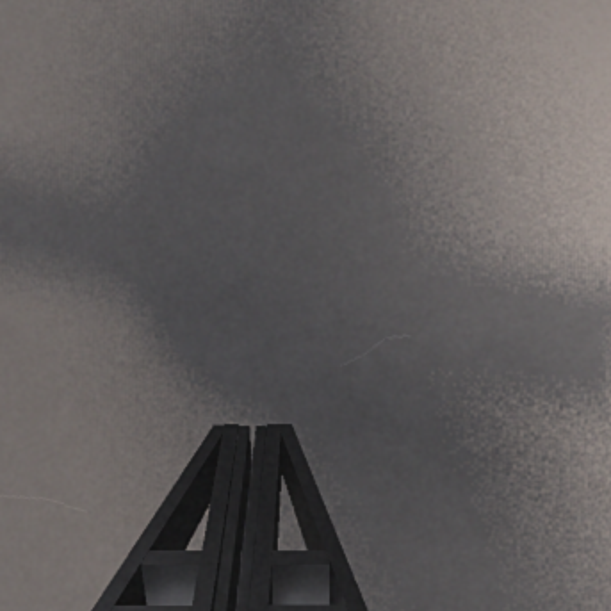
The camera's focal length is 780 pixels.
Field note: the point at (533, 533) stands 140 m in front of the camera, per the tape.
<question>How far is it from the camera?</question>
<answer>That 140 m doesn't fit this picture. I'd estimate 138 mm.</answer>
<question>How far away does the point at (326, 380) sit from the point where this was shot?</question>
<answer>144 mm</answer>
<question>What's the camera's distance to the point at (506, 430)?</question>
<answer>135 mm</answer>
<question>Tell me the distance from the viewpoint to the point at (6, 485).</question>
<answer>178 mm</answer>
